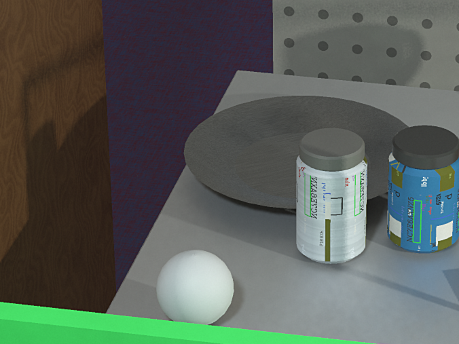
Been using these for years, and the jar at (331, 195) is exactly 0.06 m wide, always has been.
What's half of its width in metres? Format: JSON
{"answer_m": 0.03}
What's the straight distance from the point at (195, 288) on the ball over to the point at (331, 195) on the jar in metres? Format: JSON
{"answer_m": 0.16}
